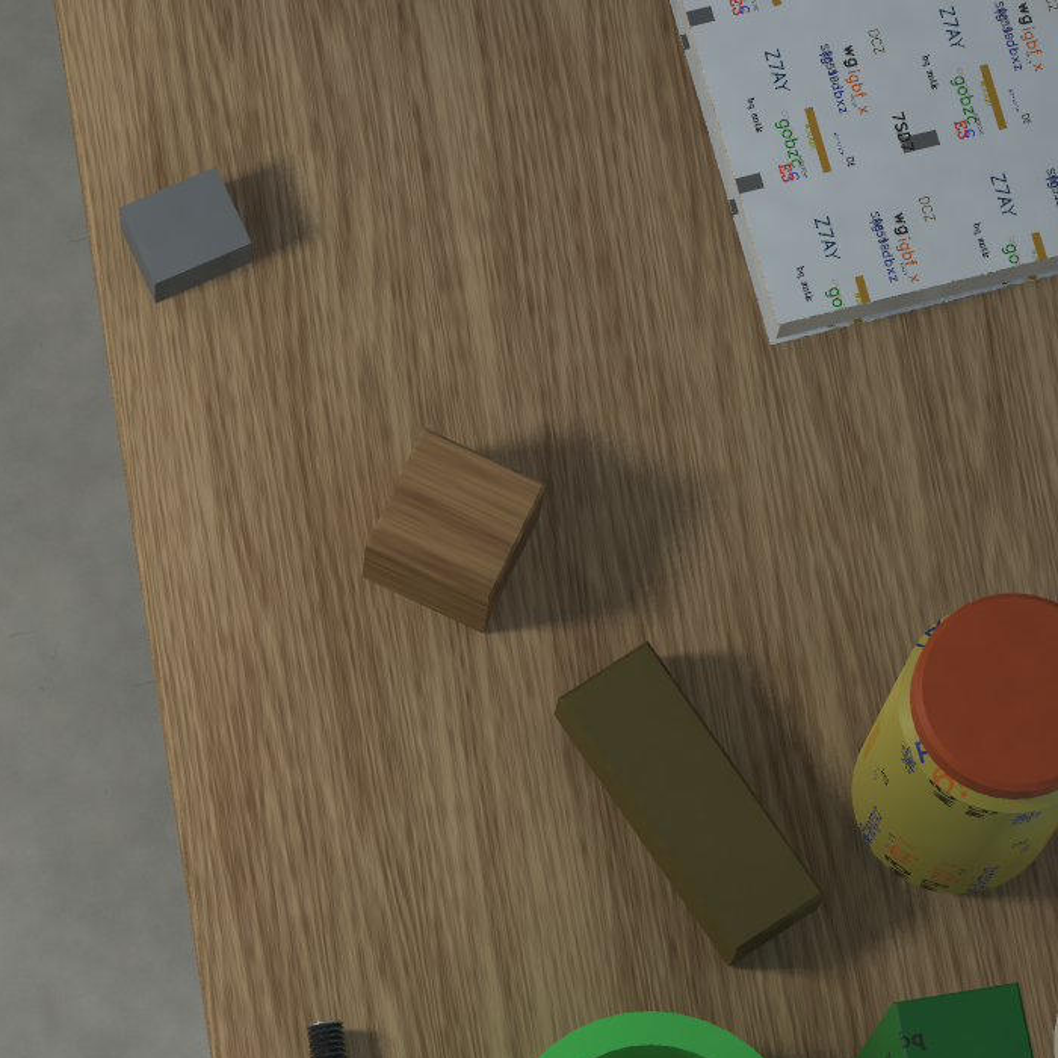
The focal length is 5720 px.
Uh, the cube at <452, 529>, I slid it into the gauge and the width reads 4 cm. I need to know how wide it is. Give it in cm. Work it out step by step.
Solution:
Real span ≈ 4.0 cm (your figure)
So the width is 4.0 cm.
